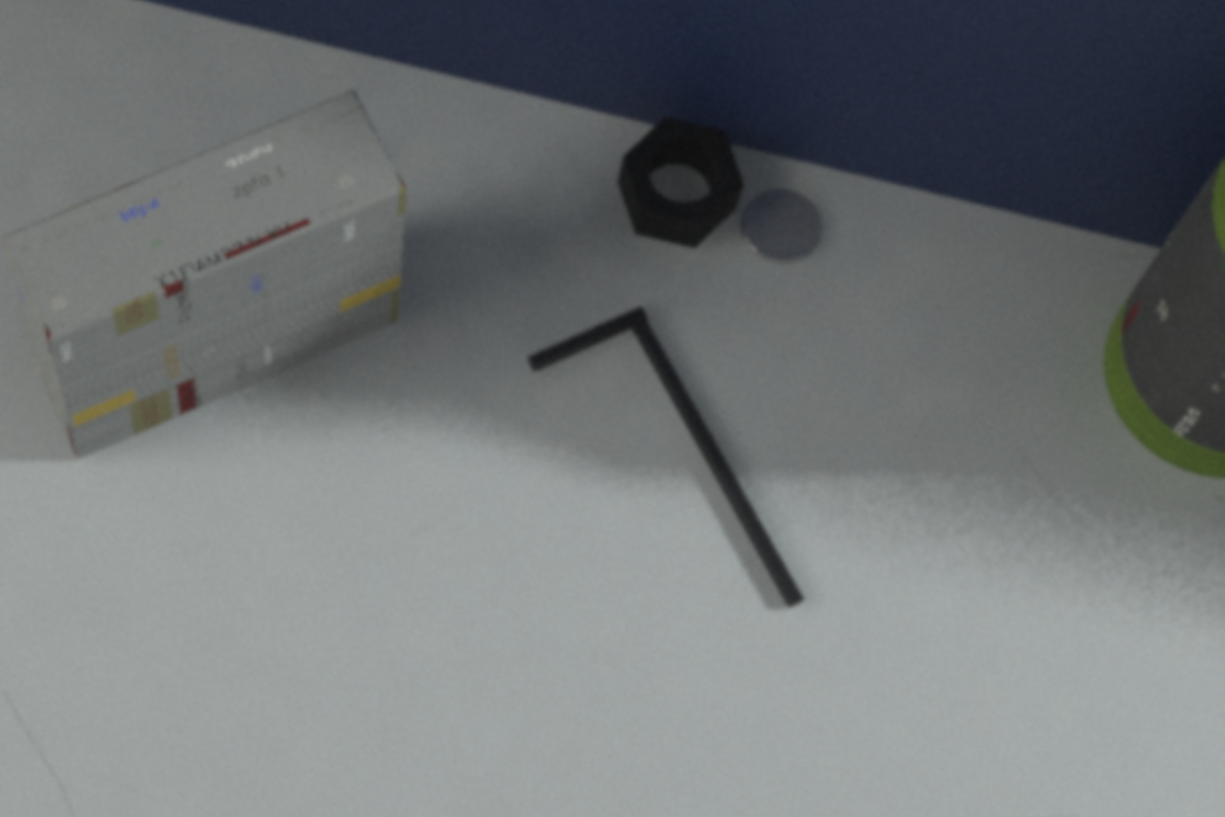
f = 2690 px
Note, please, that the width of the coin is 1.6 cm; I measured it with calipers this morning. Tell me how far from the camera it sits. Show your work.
True span = 1.6 cm (your figure)
Opposite edges: (742, 226), (820, 226)
Span in the image = 820 - 742 = 78 px
Depth = focal length * true span / span in the image = 2690 * 1.6 / 78 = 55.2 cm
